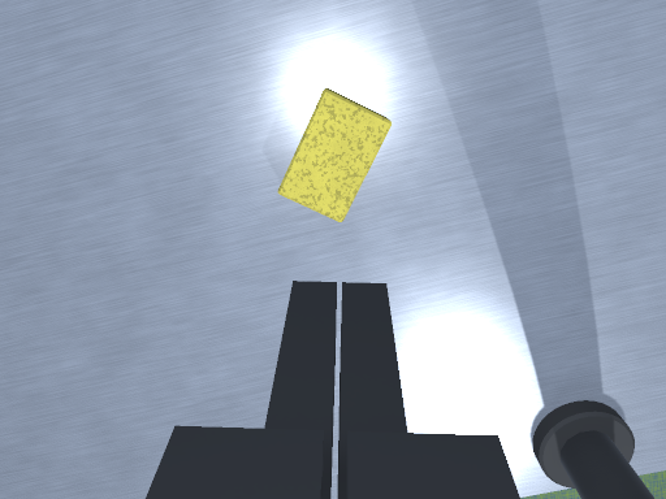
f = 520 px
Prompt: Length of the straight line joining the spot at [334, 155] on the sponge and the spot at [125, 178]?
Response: It comes to 7 inches.

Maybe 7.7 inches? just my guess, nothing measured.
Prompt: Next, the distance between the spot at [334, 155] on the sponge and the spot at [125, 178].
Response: That's roughly 7 inches.

